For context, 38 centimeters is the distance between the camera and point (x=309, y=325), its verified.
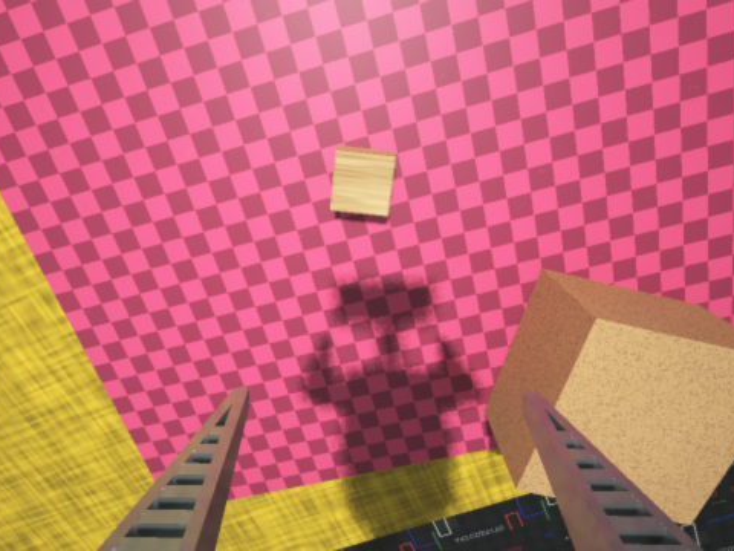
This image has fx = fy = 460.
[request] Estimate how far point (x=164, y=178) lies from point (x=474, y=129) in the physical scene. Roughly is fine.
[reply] Straight-line distance, point (x=474, y=129) to point (x=164, y=178): 23 centimeters.
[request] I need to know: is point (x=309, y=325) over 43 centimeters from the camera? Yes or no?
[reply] no
